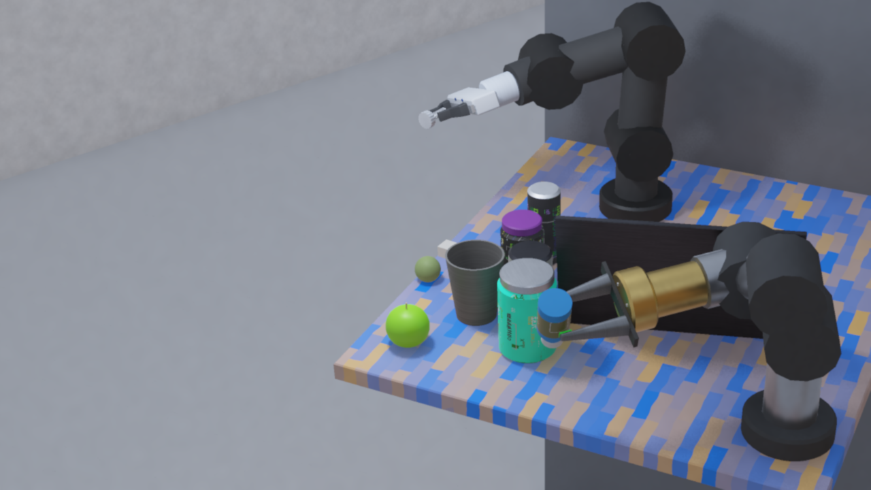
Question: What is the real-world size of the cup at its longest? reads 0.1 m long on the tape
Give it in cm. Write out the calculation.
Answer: True span = 10.0 cm (as stated)
No estimate is needed, so the answer is 10.0 cm.
